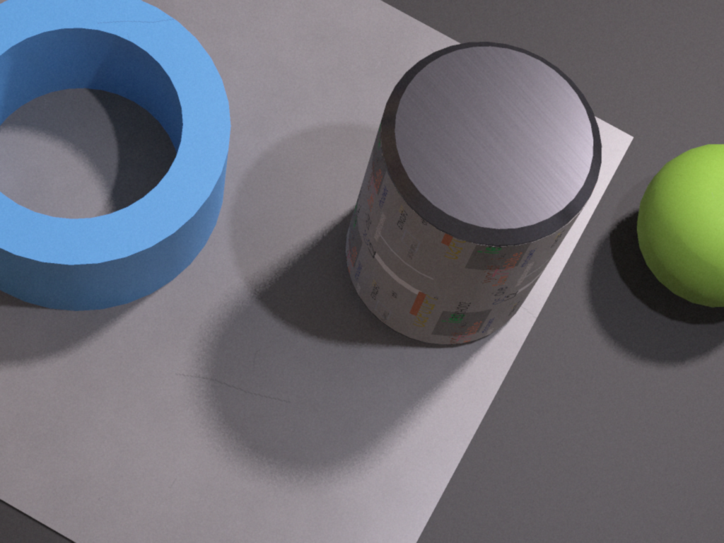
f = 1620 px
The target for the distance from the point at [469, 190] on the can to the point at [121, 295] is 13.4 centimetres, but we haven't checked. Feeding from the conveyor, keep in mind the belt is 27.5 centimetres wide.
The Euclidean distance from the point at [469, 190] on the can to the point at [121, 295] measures 15.1 centimetres.
